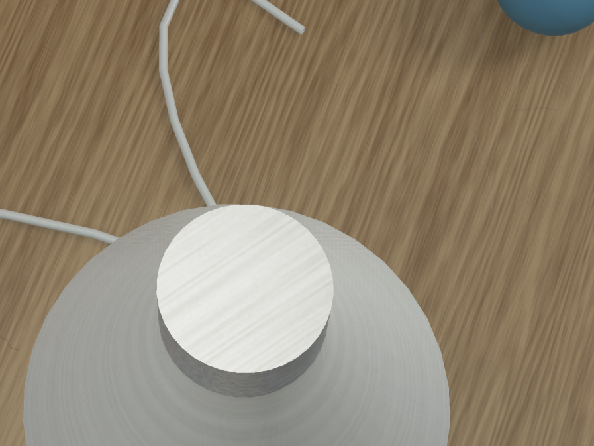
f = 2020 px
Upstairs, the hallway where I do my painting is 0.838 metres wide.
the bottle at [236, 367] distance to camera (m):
0.337
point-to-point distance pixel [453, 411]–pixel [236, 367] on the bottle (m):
0.328
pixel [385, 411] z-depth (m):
0.388
